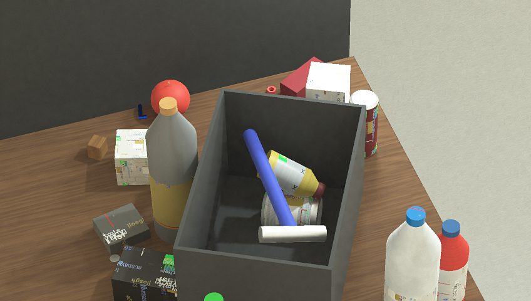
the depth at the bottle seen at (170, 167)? 2.79 metres.
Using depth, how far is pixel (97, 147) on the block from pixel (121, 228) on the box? 0.2 metres.
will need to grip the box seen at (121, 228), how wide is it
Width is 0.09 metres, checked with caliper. 0.09 metres.
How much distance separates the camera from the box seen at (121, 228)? 3.11 metres.
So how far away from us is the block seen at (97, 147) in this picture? 3.25 metres.
